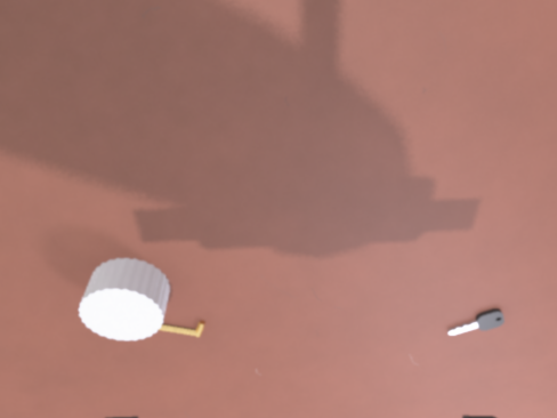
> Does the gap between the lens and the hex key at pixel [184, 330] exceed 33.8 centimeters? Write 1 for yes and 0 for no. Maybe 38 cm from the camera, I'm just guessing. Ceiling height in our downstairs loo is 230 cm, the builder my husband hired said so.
0
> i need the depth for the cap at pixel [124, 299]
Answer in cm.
Around 24.1 centimeters.
